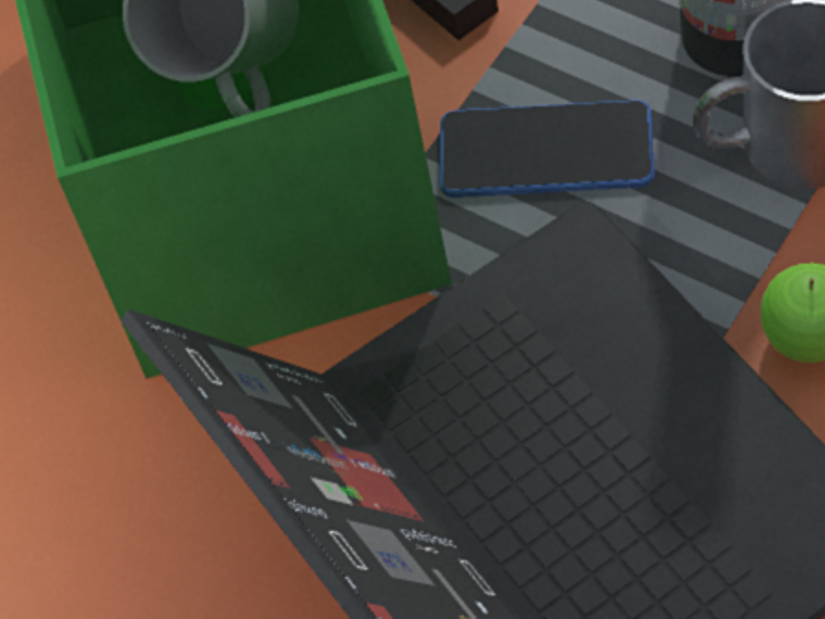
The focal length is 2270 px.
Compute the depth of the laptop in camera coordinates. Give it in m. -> 1.36 m, roughly.
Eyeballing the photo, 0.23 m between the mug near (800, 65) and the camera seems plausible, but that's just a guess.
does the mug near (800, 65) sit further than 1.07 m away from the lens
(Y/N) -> Y
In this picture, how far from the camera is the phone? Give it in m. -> Roughly 1.5 m from the viewpoint.
